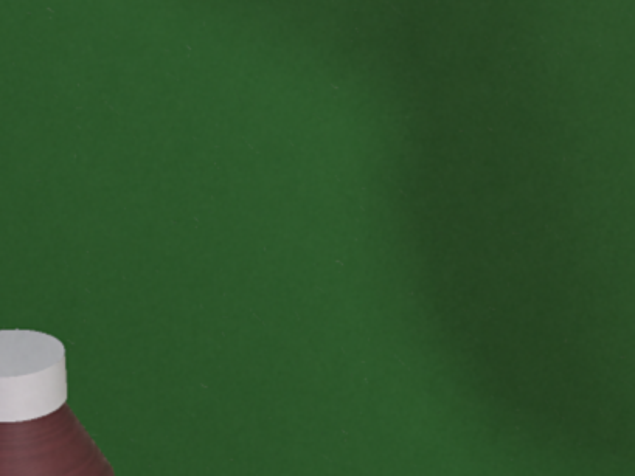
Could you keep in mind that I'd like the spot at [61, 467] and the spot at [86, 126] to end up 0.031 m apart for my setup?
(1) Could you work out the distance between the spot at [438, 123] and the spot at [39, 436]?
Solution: Around 0.217 m.
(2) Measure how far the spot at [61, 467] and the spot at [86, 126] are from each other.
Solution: Around 0.282 m.
